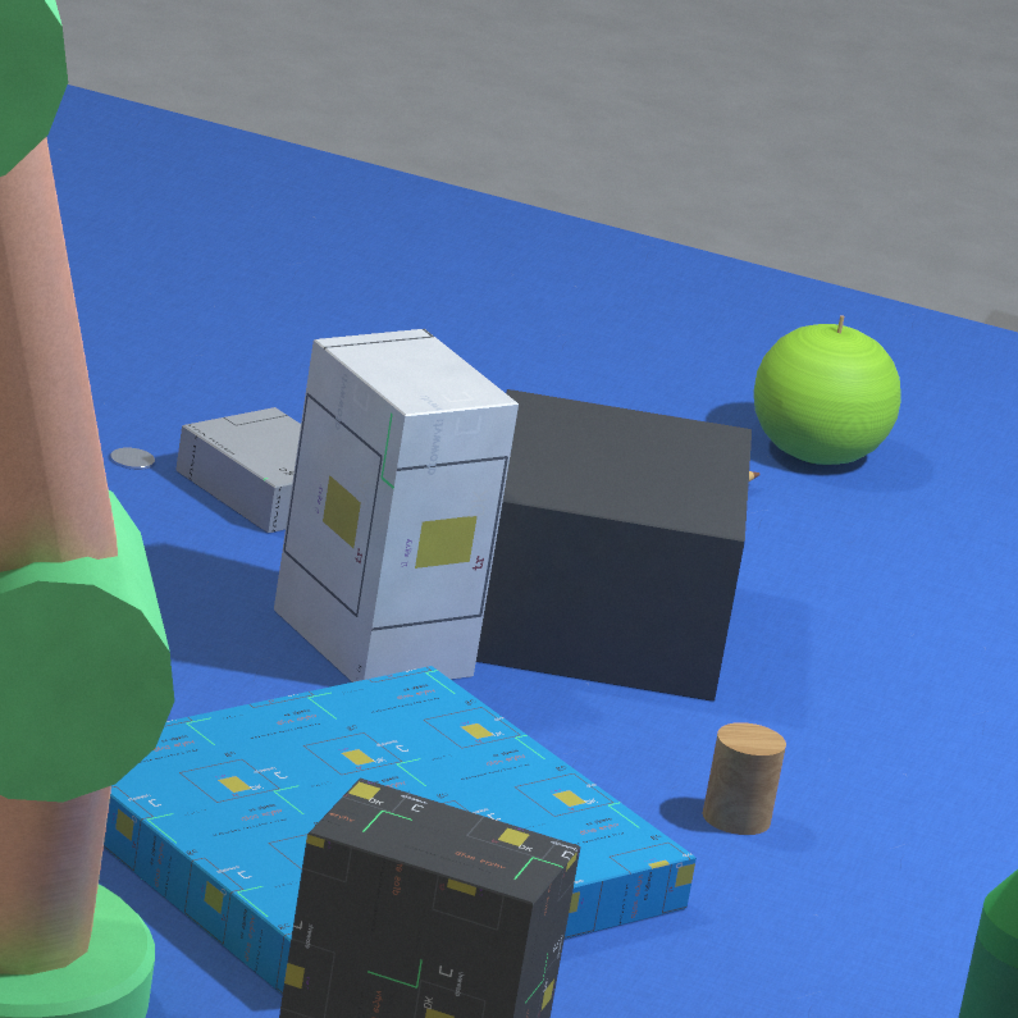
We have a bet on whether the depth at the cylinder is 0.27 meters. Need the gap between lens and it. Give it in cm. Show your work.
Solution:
Physical span ≈ 5.5 cm
Endpoints: (733, 832), (754, 724)
Span in the image = √((754 - 733)² + (832 - 724)²) = 110 px
Focal length ≈ 5330 px
Depth = focal length × physical span / span in the image = 5330 × 5.5 / 110 = 266.5 cm
